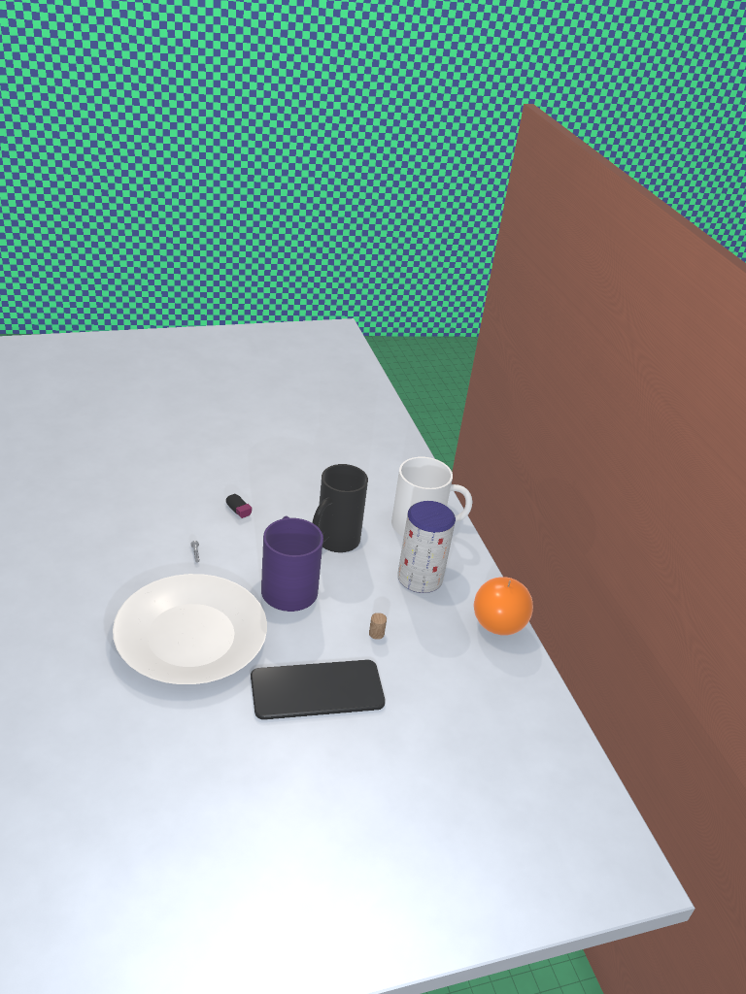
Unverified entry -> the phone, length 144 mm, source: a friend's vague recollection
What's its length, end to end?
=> Around 159 mm
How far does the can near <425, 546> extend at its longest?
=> Around 132 mm
